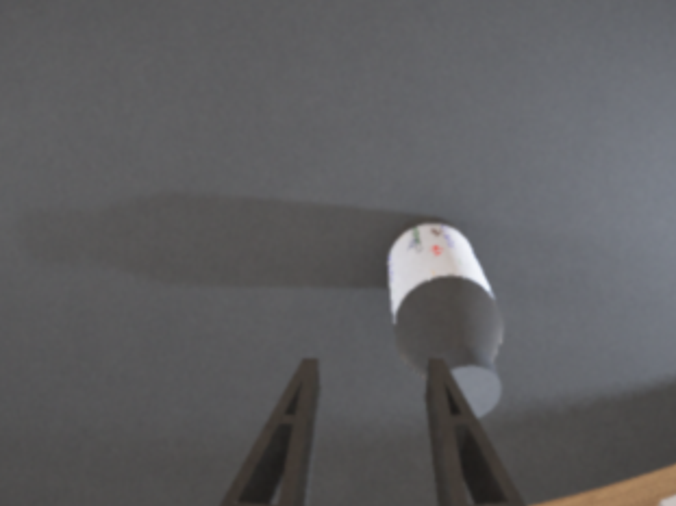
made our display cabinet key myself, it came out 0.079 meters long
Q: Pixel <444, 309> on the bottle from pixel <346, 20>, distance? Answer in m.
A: 0.169 meters
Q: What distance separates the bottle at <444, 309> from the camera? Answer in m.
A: 0.201 meters
